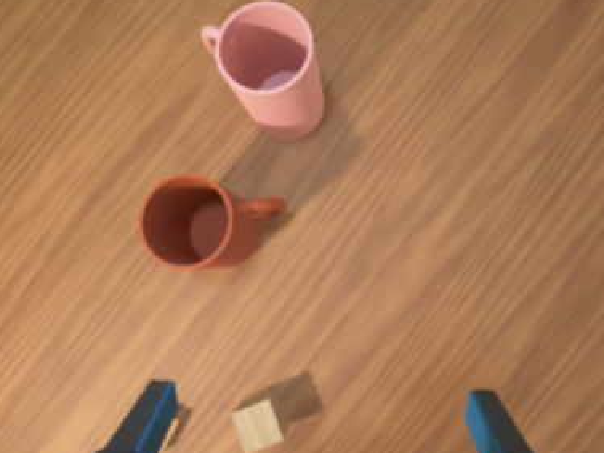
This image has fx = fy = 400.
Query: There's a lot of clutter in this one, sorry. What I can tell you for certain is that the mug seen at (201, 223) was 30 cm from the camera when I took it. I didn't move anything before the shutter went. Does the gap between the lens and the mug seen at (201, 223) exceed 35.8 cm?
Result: No
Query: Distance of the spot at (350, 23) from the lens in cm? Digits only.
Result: 30.2
